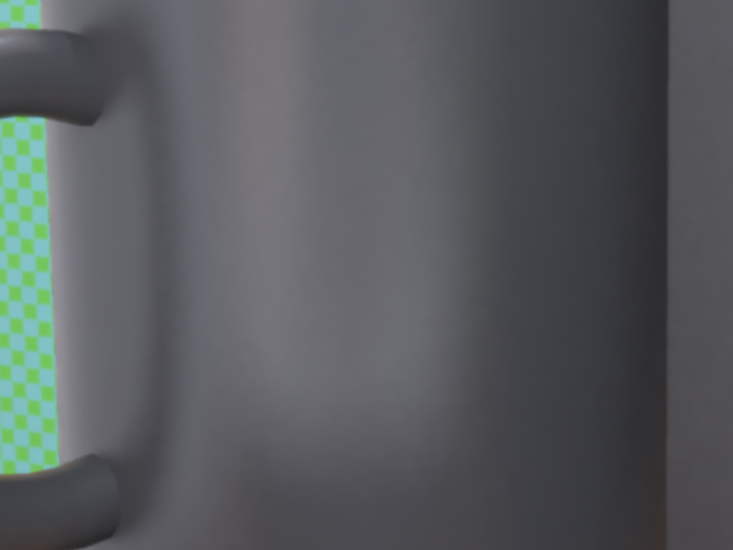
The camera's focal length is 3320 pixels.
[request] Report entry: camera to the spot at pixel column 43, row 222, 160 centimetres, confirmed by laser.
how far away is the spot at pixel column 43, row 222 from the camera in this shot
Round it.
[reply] 160 centimetres.
